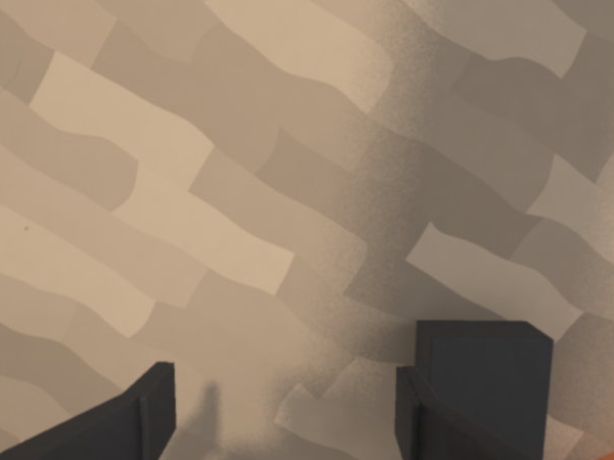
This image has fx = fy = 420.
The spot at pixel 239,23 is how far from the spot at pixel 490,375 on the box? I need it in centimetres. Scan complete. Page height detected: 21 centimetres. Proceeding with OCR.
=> ~20.1 centimetres.
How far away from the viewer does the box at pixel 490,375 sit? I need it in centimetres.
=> ~19.4 centimetres.
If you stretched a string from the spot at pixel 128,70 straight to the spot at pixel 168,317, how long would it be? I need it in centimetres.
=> ~12.4 centimetres.
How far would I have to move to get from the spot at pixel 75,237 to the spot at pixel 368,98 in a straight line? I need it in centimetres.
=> ~16.2 centimetres.
